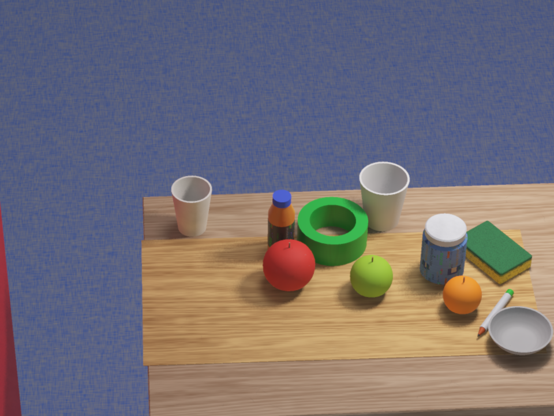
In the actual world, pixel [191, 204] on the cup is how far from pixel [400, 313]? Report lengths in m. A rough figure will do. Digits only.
0.4
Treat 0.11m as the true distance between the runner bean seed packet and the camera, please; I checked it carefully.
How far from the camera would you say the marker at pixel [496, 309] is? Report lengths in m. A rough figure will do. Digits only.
3.2
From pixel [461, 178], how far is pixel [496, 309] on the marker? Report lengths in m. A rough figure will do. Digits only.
1.4
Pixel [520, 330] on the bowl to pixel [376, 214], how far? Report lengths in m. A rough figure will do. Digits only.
0.3
